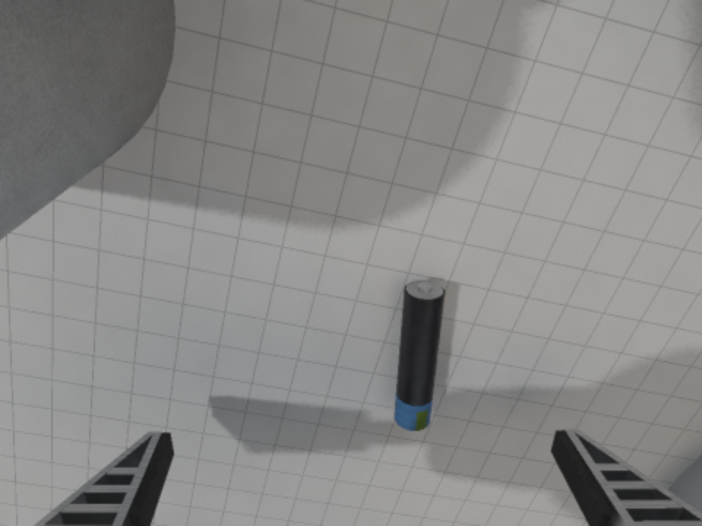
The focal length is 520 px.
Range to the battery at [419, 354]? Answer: 13.8 cm
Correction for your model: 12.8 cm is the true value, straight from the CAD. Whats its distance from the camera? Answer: 12.8 cm
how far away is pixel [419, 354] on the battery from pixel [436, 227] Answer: 3.1 cm
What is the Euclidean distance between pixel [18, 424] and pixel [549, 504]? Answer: 16.2 cm
